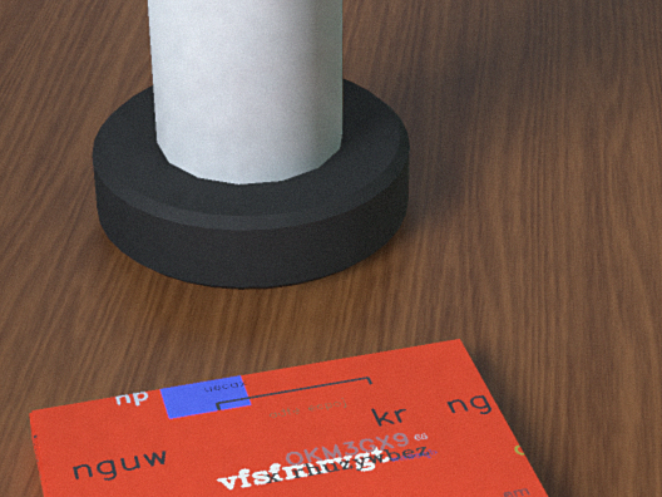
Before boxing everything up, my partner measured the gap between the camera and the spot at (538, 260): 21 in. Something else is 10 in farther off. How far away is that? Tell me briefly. That would be 31 in.
